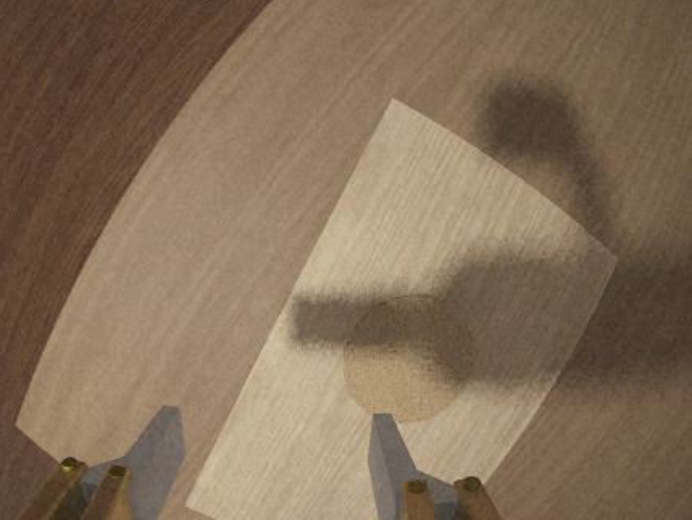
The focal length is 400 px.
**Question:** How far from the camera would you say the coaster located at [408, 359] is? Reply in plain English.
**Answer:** 25.6 centimeters or so.

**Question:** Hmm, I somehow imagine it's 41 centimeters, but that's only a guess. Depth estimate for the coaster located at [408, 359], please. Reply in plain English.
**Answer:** About 25.6 centimeters from the camera.

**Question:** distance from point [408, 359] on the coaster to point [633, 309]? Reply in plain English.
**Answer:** Looks like 20.4 centimeters.

